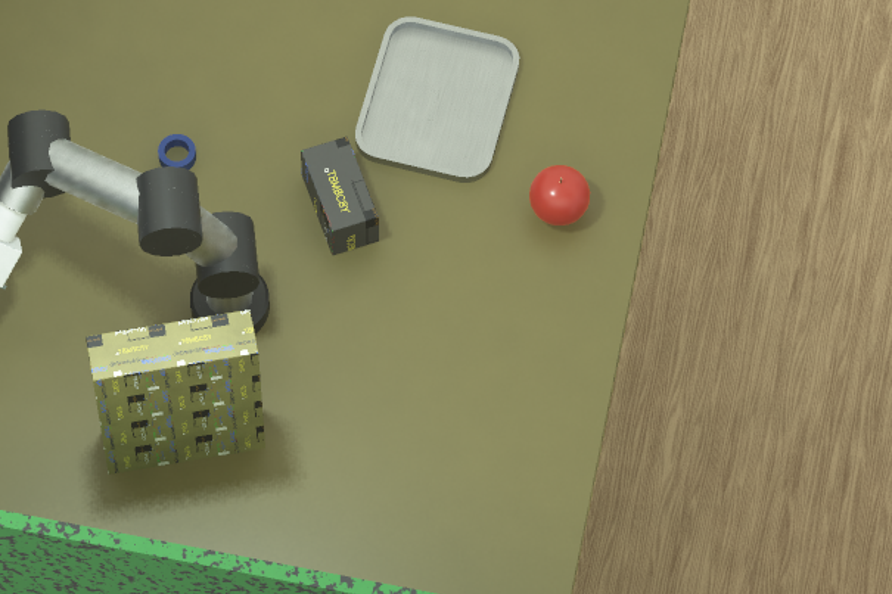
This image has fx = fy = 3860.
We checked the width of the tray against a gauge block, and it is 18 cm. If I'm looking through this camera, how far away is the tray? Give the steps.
Physical size ~ 18.0 cm (your figure)
Edge pixels: (371, 80), (502, 118)
Size in pixels = sqrt((502 - 371)**2 + (118 - 80)**2) = 136 px
Distance = focal length * physical size / size in pixels = 3860 * 18.0 / 136 = 510.9 cm
